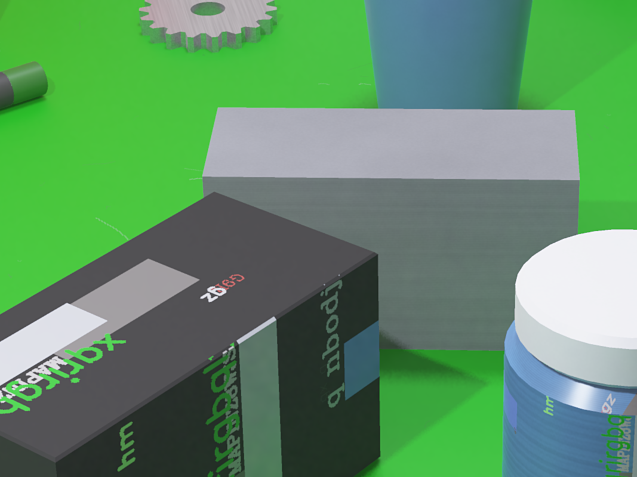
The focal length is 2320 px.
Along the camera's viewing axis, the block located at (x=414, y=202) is 0.74 m out.
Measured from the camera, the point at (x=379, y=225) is 0.75 m away.
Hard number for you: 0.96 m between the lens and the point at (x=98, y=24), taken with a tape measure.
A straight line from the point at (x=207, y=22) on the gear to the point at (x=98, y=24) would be 0.05 m long.
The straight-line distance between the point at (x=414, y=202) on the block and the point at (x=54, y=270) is 0.14 m.
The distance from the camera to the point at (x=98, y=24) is 0.96 m.
